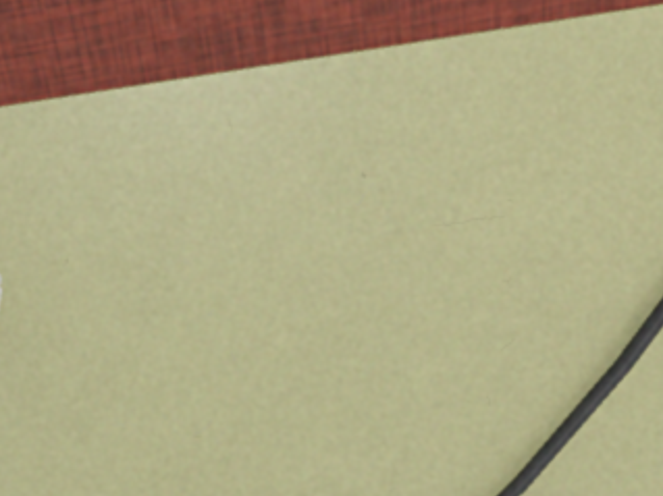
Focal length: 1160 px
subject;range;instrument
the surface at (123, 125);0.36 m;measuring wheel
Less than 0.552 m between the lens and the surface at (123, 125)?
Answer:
yes
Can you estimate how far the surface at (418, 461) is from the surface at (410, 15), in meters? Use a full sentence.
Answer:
As the crow flies, the surface at (410, 15) to the surface at (418, 461) is 0.163 m.
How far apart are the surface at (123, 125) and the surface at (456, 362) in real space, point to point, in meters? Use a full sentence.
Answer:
The 3D distance between the surface at (123, 125) and the surface at (456, 362) comes to 0.145 m.
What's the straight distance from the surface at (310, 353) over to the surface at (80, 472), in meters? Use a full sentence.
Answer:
Taking depth into account, the surface at (310, 353) and the surface at (80, 472) are 0.094 m apart.
